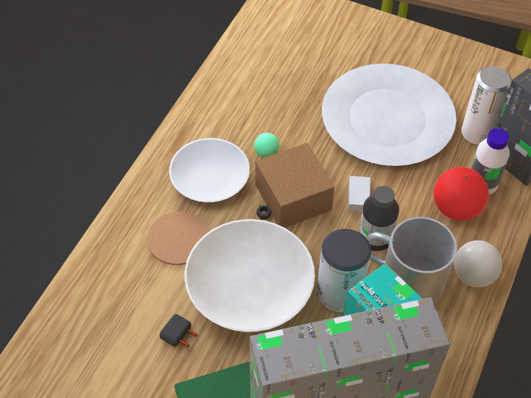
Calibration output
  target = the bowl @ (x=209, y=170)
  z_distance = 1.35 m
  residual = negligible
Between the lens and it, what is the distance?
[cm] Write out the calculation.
Depth ≈ 135.0 cm (as stated)
So the depth is 135.0 cm.
